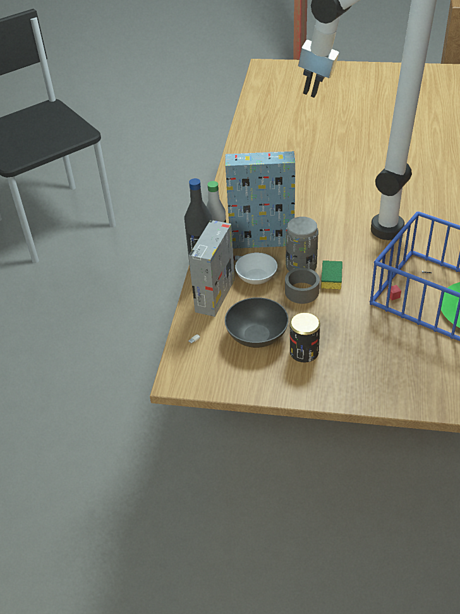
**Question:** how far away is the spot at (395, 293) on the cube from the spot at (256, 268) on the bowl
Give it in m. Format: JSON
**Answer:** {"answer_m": 0.4}

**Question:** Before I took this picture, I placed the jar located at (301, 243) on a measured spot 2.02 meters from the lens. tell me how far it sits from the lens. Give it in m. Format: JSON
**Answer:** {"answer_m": 2.02}

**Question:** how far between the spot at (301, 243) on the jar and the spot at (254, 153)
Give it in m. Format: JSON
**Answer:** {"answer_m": 0.28}

